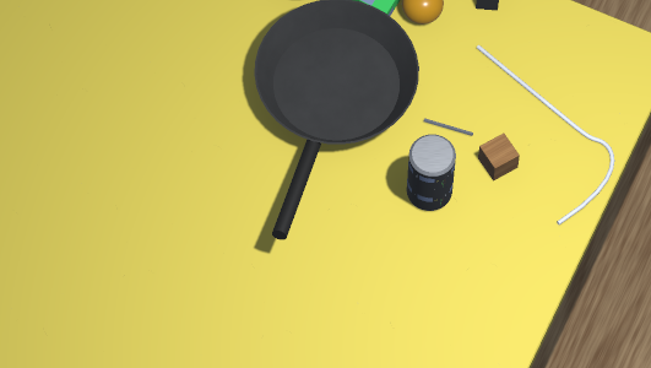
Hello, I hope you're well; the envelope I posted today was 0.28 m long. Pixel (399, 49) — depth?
4.37 m
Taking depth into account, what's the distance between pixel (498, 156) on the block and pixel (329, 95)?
0.27 m
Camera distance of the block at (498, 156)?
4.27 m
